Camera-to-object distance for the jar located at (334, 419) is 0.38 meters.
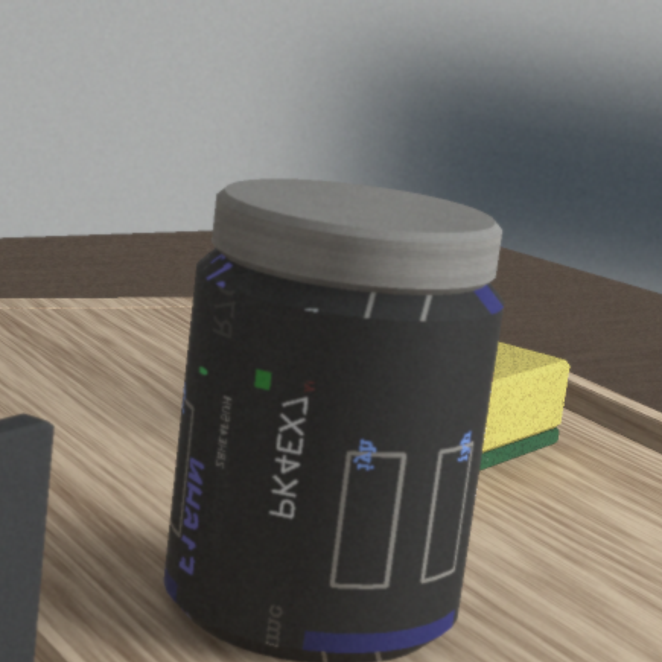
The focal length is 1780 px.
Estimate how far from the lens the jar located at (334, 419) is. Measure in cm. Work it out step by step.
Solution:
Depth = 38.0 cm (your figure)
There's nothing to calculate: the depth is 38.0 cm.
